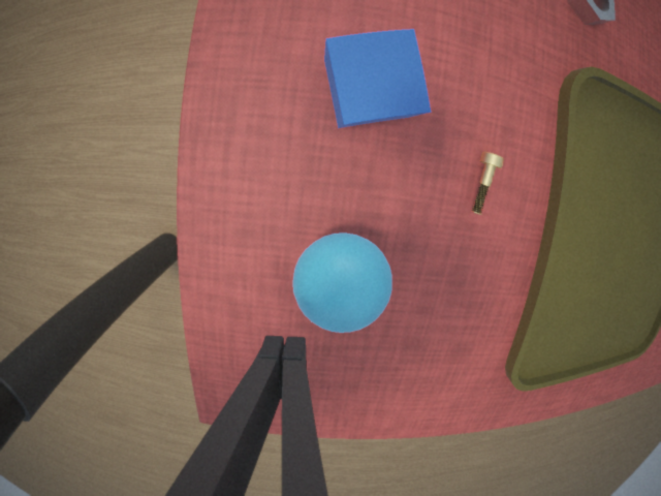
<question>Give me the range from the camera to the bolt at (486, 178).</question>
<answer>7.1 inches</answer>
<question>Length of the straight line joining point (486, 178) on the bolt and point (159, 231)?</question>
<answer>34.9 inches</answer>
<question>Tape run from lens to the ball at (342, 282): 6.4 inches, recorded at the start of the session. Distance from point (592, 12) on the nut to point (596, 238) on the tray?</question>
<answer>7.8 inches</answer>
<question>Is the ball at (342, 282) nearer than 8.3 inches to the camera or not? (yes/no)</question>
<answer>yes</answer>
